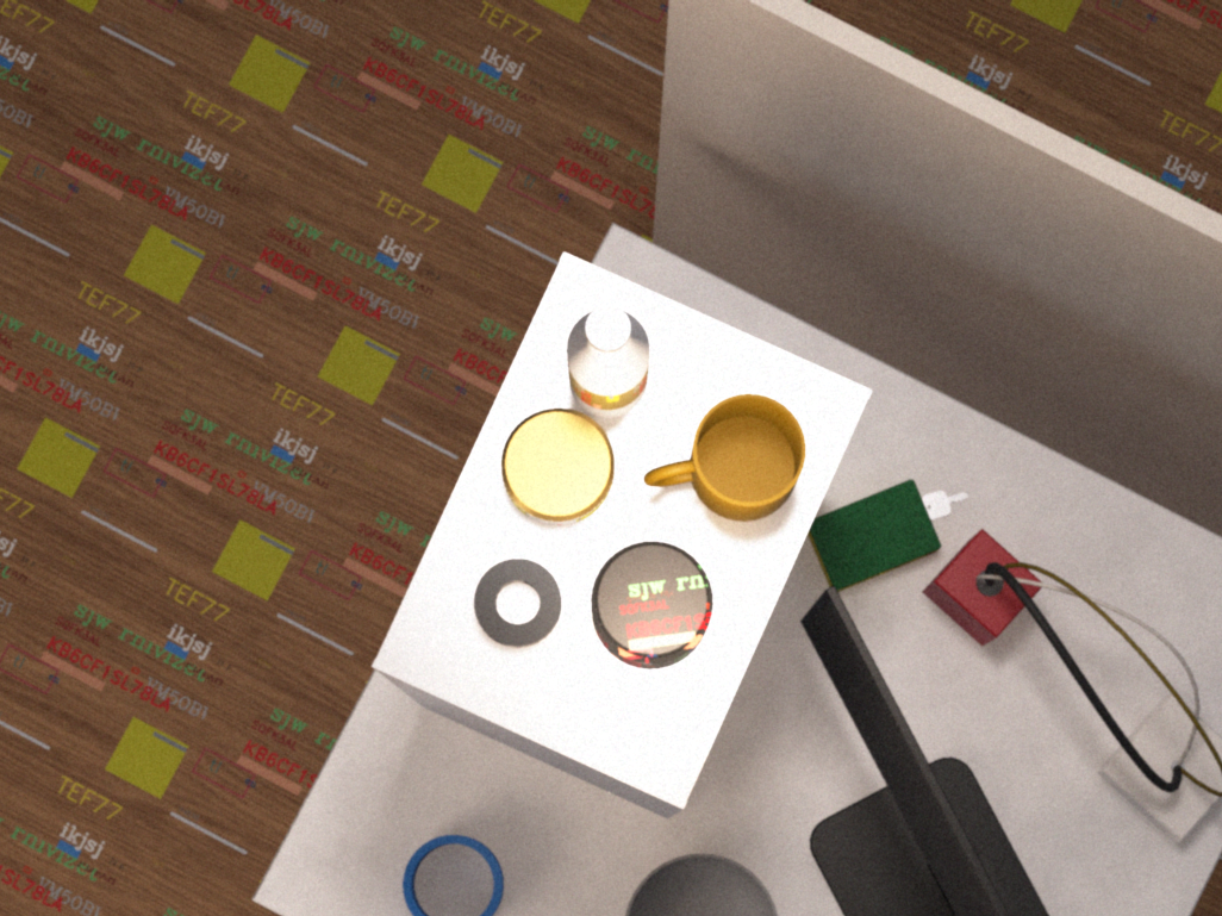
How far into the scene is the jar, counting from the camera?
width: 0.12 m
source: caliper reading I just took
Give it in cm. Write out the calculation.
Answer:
Real size ≈ 12.0 cm (given)
Edges: (591, 605), (712, 605)
Size in pixels = 712 − 591 = 121 px
Focal length ≈ 3220 px
Distance = focal length × real size / size in pixels = 3220 × 12.0 / 121 = 319.3 cm
